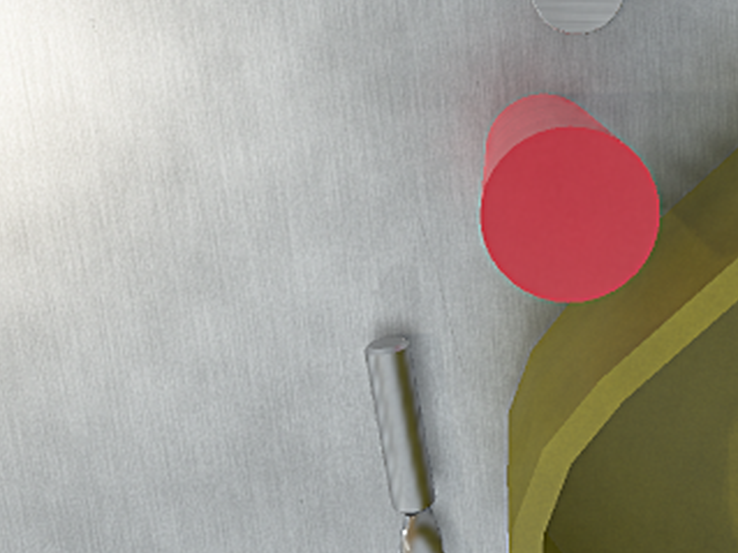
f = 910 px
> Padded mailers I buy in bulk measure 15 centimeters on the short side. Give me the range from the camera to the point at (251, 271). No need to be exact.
About 25 centimeters.
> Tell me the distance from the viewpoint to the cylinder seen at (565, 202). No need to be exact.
15 centimeters.
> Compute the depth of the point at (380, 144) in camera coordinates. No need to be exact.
24 centimeters or so.
